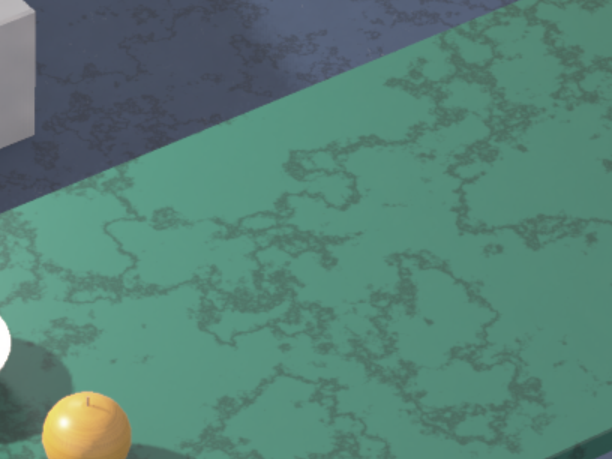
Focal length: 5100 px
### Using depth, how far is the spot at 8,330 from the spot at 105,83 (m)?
1.79

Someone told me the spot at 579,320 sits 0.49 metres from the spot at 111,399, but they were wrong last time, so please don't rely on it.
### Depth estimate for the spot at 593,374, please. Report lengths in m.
4.74

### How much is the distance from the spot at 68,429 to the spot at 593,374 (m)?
0.52

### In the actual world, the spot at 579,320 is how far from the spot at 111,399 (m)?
0.48

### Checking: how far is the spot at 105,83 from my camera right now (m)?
6.45

